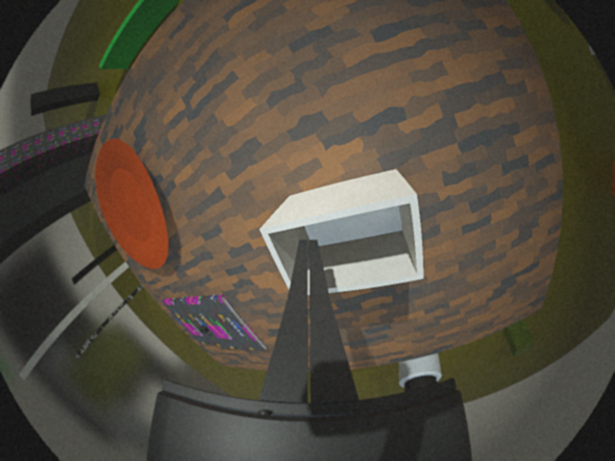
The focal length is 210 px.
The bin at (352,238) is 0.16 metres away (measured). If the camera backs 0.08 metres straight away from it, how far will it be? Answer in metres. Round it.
It works out to 0.24 metres.
